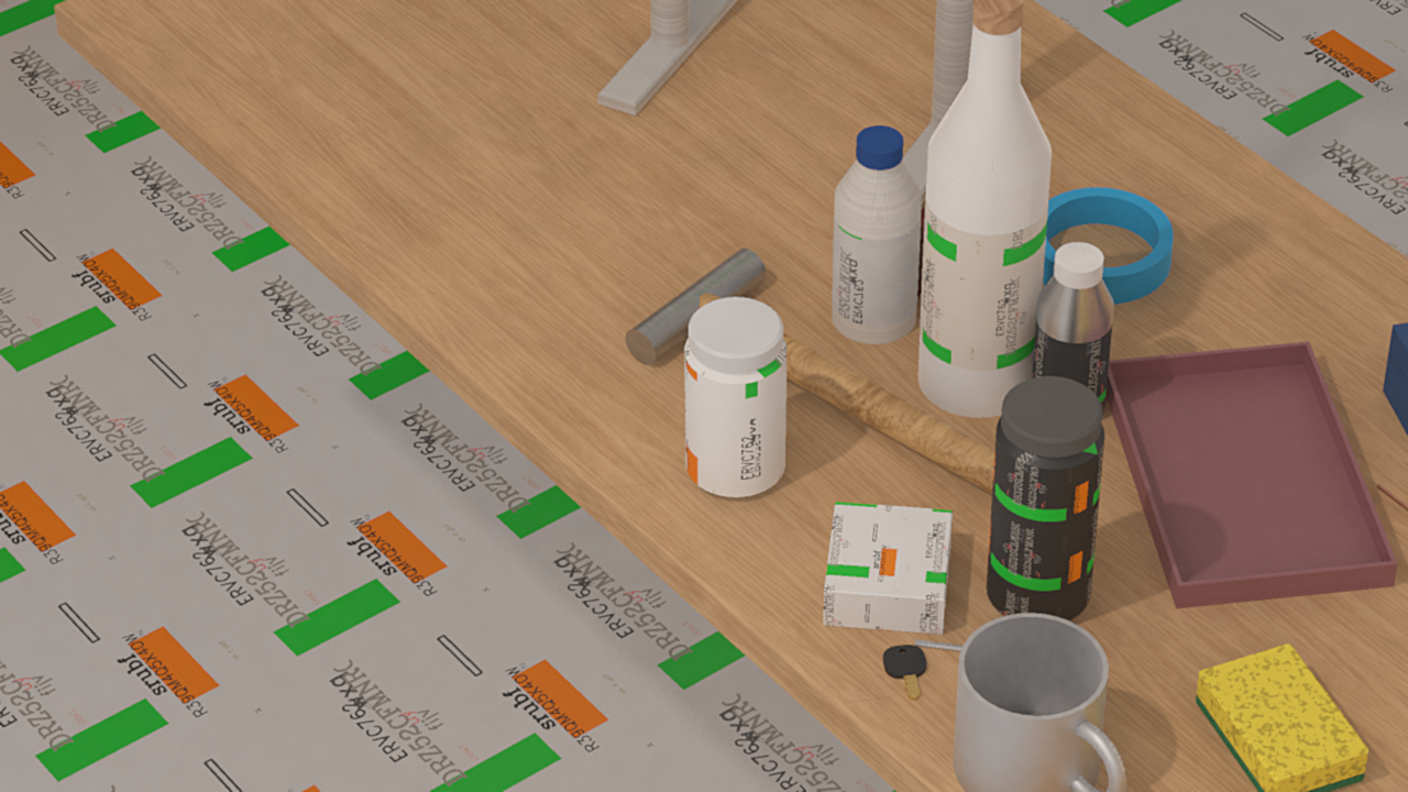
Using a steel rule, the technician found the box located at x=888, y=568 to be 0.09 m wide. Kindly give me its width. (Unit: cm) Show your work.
Physical span = 9.0 cm (as stated)
So the width is 9.0 cm.
